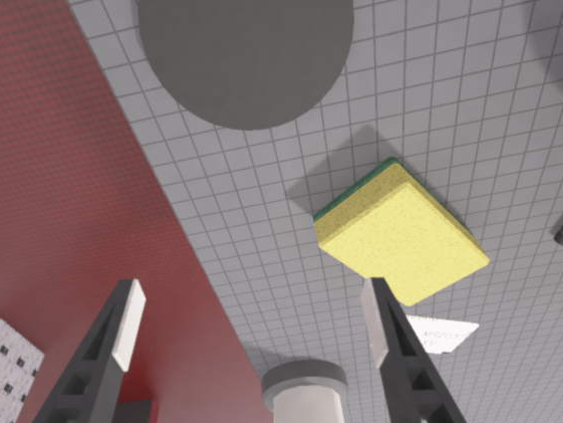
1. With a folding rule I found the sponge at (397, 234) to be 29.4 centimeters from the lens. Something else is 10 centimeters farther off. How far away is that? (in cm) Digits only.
39.4
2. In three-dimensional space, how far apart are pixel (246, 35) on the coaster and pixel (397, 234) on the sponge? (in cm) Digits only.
18.2
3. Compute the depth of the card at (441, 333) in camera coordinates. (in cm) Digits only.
46.8
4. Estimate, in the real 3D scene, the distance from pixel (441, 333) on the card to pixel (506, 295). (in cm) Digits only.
8.8
